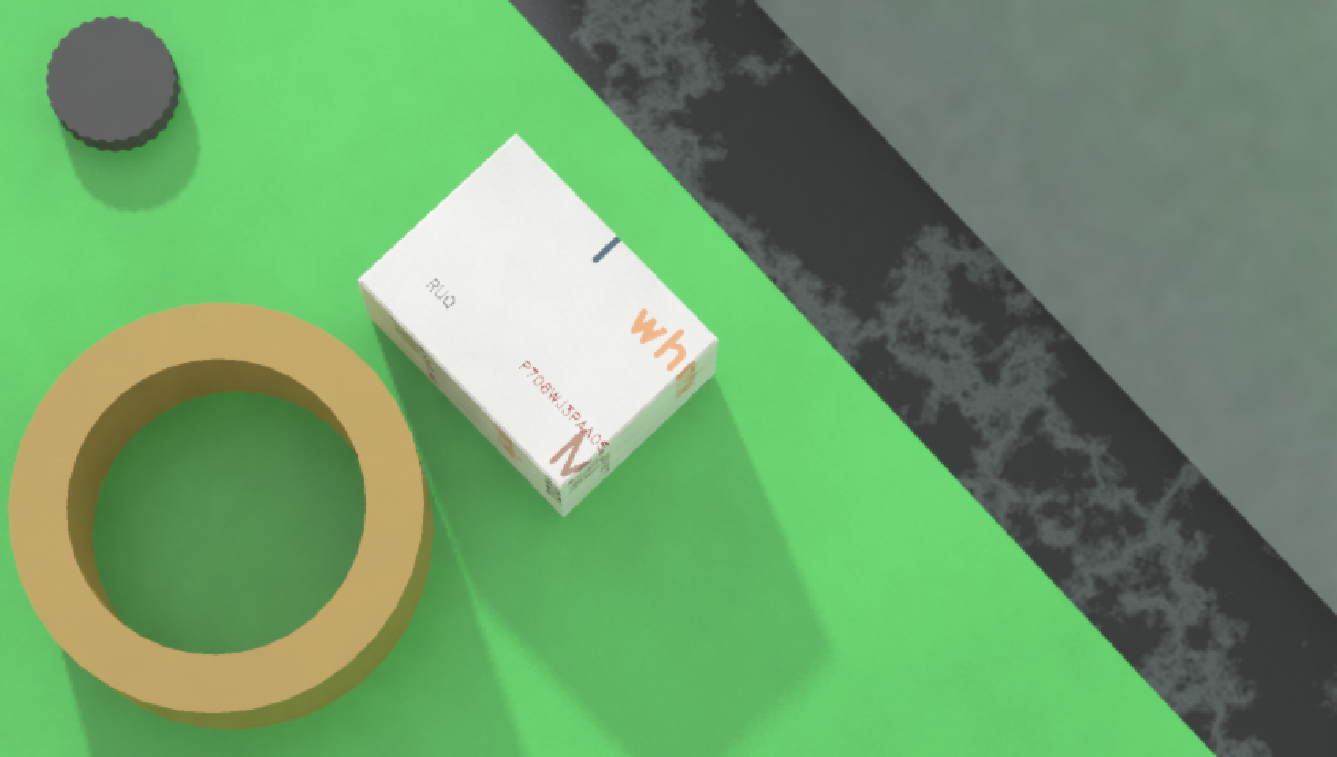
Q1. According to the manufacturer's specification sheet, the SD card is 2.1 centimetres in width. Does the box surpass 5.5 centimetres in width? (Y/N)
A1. Y.

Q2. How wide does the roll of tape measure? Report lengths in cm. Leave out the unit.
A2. 11.1

